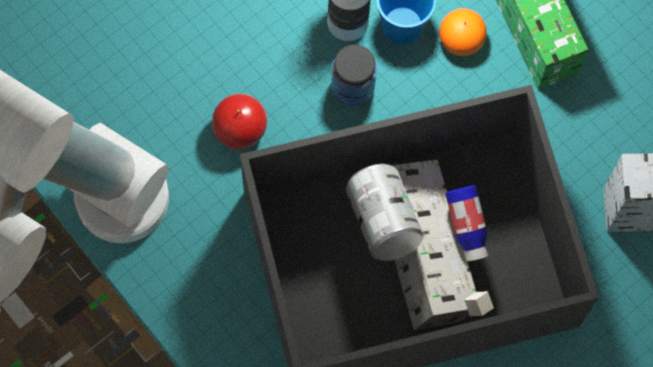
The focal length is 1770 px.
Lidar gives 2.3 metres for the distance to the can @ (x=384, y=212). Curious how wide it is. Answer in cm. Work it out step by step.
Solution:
Distance from the camera = 230.0 cm (as stated)
Opposite edges: (359, 222), (409, 202)
Apparent span = sqrt((409 - 359)**2 + (222 - 202)**2) = 54 px
Actual span = distance from the camera * apparent span / focal length = 230.0 * 54 / 1770 = 7.0 cm
